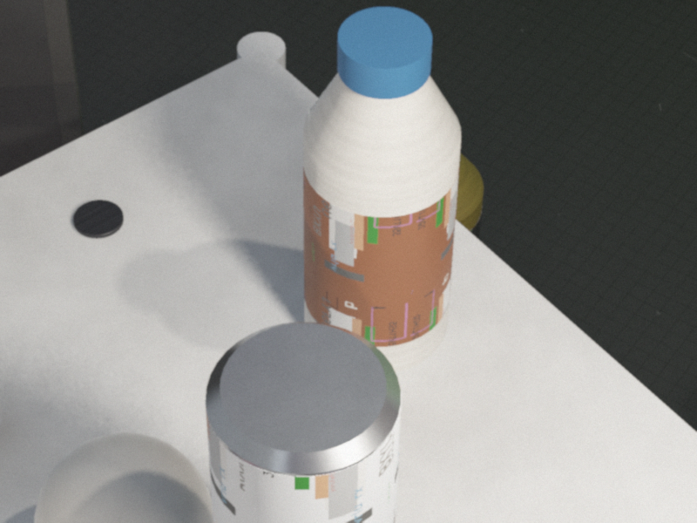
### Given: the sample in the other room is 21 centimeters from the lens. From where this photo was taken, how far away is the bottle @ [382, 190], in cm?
Close to 64.2 centimeters.

